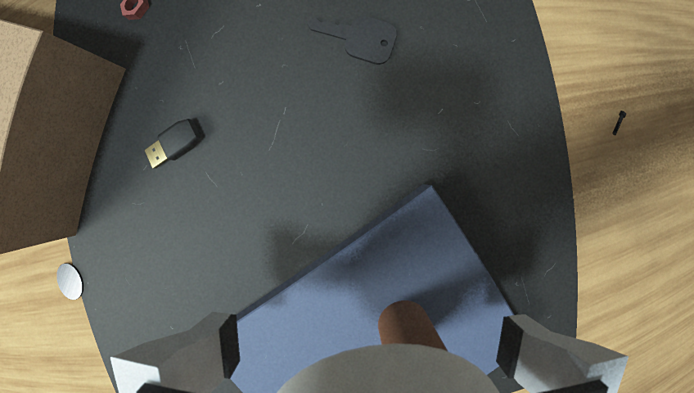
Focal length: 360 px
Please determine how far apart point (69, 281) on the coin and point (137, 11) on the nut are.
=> The 3D distance between point (69, 281) on the coin and point (137, 11) on the nut comes to 7.1 inches.
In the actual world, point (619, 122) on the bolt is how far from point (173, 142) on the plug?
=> A string stretched from point (619, 122) on the bolt to point (173, 142) on the plug would measure 10.6 inches.
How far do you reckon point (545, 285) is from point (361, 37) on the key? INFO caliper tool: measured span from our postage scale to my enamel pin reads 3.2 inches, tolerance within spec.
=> The 3D distance between point (361, 37) on the key and point (545, 285) comes to 7.1 inches.
